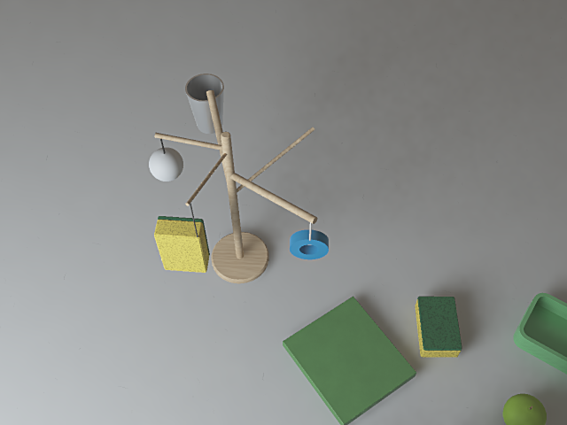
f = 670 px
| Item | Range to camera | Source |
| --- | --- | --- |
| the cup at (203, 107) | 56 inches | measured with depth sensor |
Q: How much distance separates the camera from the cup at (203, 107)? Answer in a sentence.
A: The answer is 56 inches.
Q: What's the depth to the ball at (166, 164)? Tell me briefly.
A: 50.3 inches.
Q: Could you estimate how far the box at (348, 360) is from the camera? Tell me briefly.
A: 56.2 inches.
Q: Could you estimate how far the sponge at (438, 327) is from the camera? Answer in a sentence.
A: The camera is 57 inches from the sponge at (438, 327).
